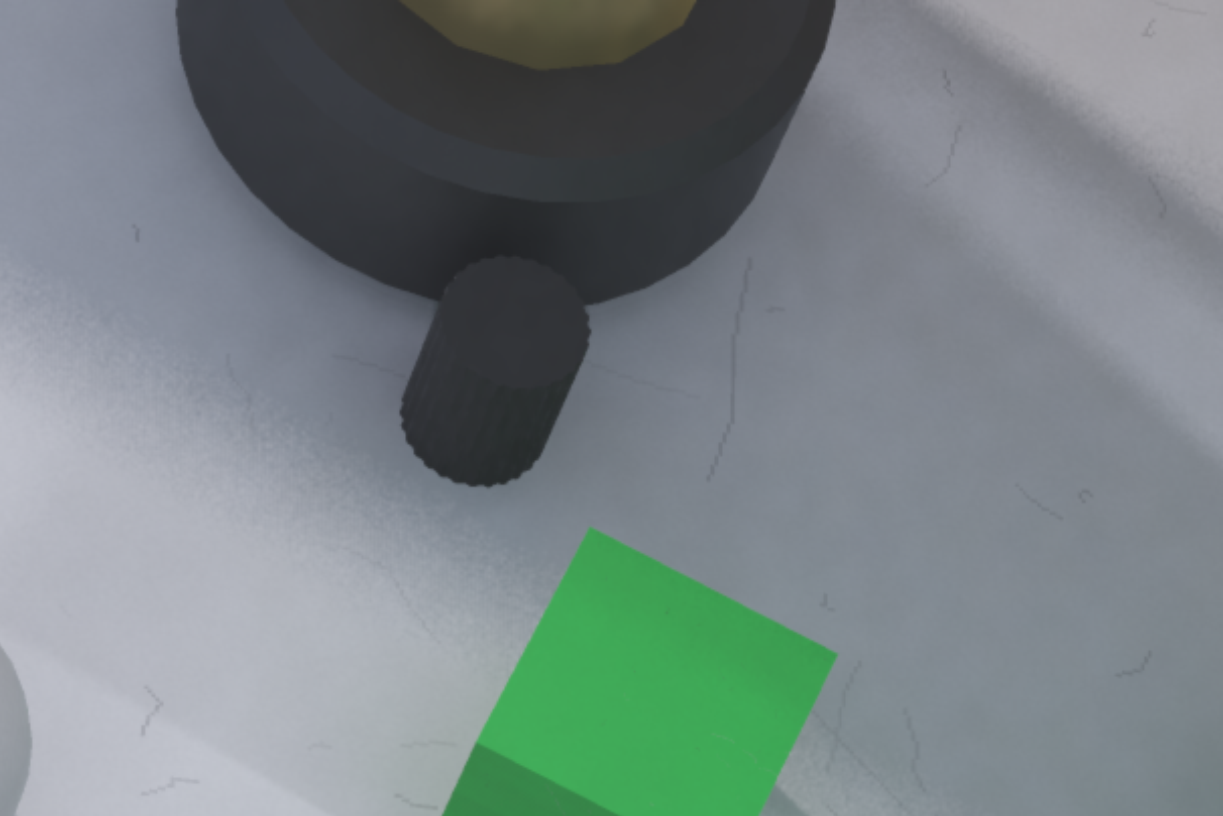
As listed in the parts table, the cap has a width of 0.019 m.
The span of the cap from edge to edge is 0.019 m.
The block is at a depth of 0.722 m.
